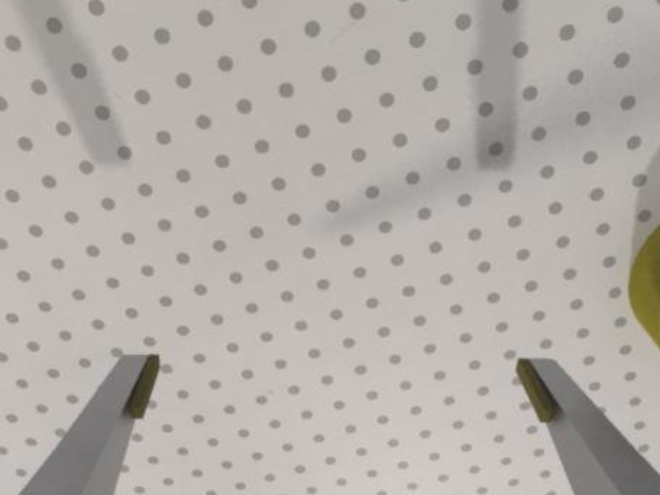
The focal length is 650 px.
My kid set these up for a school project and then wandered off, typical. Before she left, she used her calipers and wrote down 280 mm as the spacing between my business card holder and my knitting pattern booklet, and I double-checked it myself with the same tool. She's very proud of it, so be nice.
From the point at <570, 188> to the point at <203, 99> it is 96 mm.
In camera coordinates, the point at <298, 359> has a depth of 195 mm.
